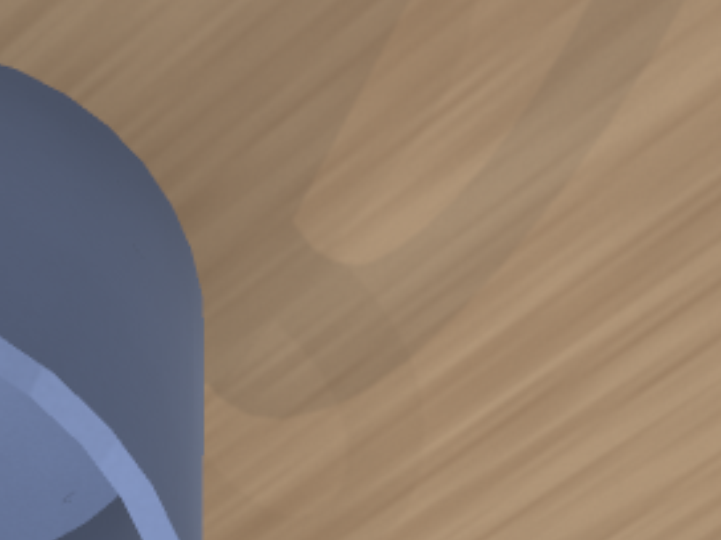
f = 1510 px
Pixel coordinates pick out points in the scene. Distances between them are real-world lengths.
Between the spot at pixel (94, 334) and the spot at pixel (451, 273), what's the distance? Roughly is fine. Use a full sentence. The 3D distance between the spot at pixel (94, 334) and the spot at pixel (451, 273) comes to 8 cm.
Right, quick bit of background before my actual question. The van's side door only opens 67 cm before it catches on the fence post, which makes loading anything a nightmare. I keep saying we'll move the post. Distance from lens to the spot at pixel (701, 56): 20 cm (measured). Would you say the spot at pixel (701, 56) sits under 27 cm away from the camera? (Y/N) Y
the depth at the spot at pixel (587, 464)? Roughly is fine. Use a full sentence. The camera depth at the spot at pixel (587, 464) is 22 cm.
